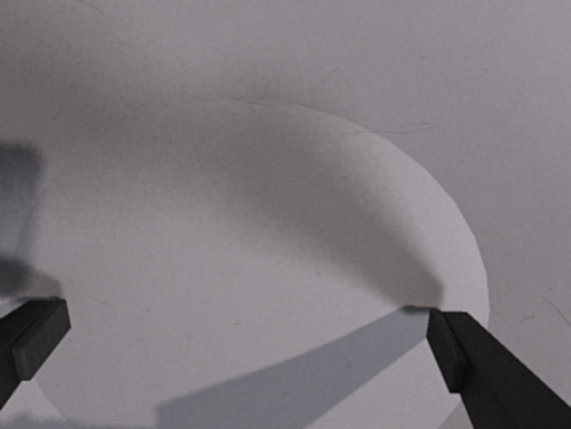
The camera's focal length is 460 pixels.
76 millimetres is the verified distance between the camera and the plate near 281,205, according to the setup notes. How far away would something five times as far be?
380 millimetres
